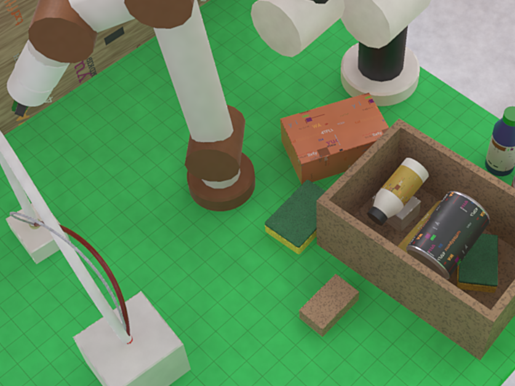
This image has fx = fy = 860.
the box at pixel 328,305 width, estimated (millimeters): 50
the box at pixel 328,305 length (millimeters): 85
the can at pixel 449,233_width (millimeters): 72
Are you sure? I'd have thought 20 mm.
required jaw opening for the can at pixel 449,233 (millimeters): 72
